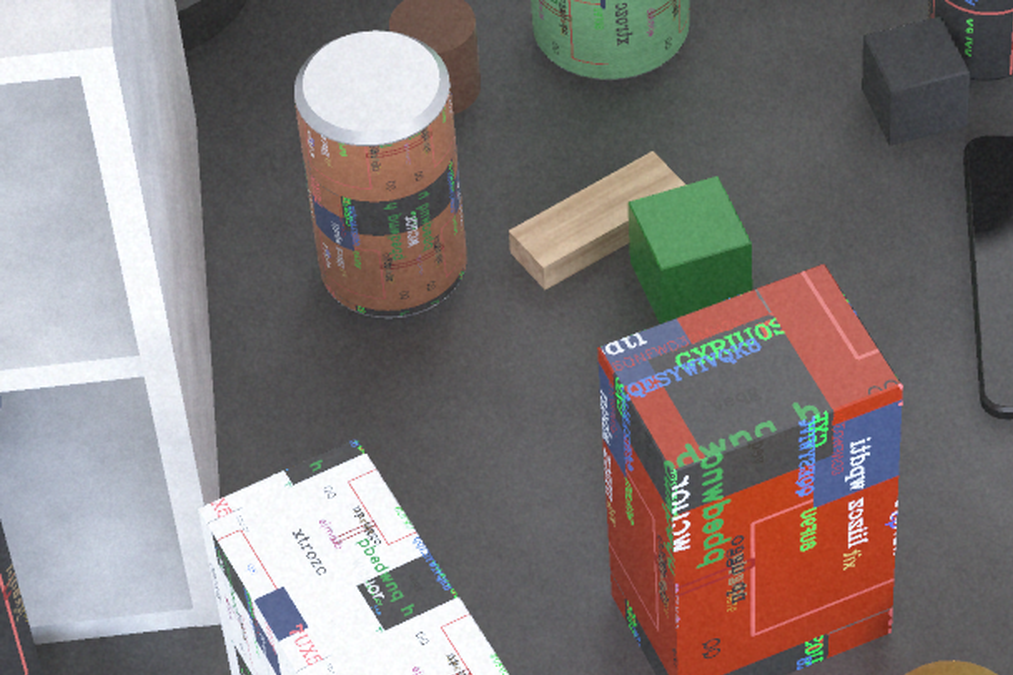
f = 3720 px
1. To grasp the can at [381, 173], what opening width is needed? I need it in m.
0.07 meters.
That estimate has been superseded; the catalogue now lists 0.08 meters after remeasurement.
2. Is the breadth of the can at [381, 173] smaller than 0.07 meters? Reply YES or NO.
NO.
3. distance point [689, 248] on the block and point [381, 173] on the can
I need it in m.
0.17 meters.
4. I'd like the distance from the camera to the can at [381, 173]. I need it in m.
1.92 meters.
